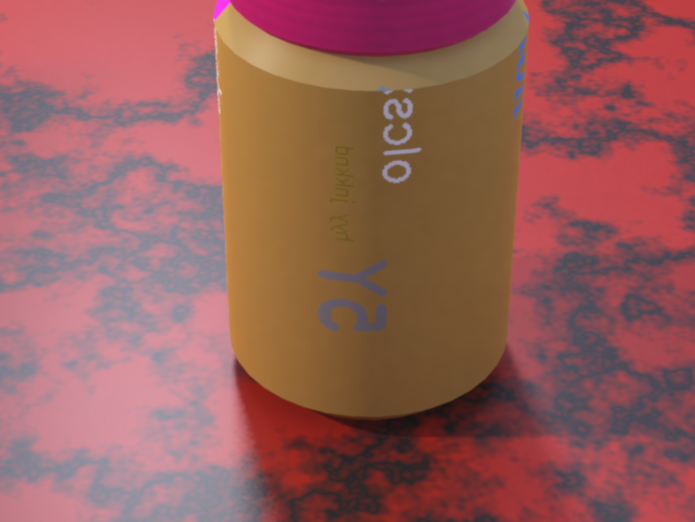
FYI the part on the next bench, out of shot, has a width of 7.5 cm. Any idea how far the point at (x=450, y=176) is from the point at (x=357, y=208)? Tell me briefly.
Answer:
About 2 cm.
